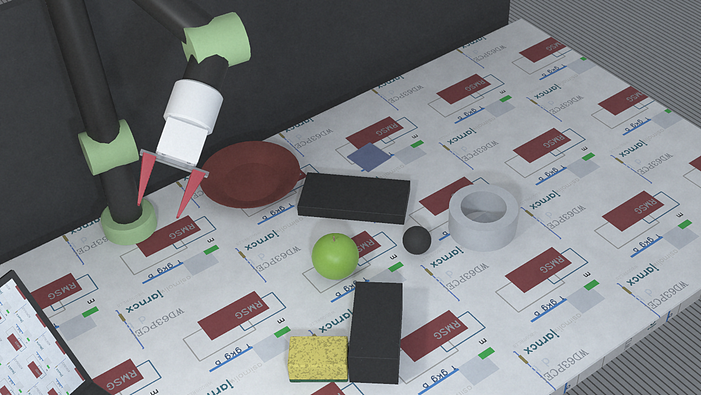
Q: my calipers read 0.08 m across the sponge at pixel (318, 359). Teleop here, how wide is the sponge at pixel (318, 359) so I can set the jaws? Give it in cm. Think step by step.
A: True span = 8.0 cm (from the question)
No estimate is needed, so the answer is 8.0 cm.
